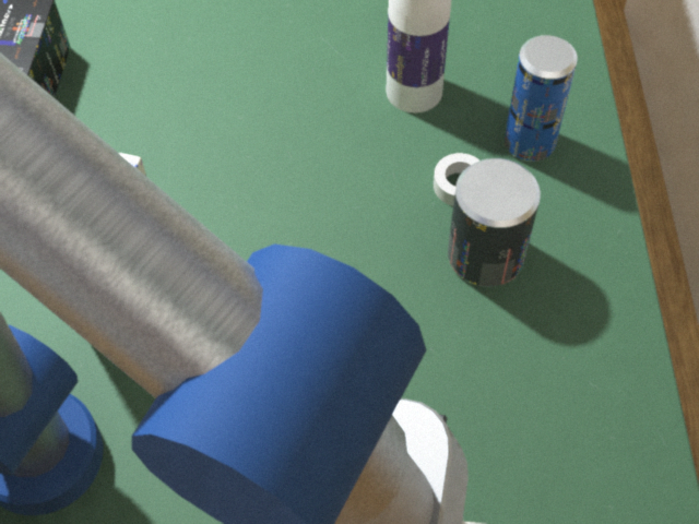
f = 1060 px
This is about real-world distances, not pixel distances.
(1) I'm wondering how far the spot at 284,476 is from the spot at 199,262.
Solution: about 0.082 metres
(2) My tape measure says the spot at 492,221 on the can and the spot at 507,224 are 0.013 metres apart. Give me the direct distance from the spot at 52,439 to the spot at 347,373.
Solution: about 0.523 metres
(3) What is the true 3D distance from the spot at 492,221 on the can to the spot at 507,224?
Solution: 0.013 metres
